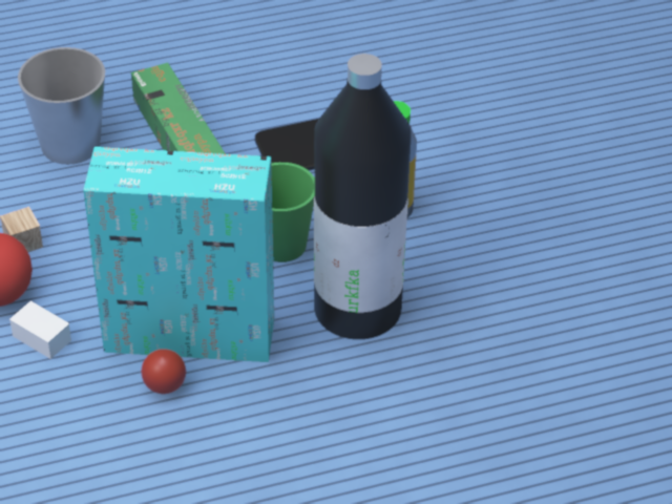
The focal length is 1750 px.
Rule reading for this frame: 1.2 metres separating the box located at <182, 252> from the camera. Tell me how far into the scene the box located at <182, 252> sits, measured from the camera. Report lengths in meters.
1.2 metres
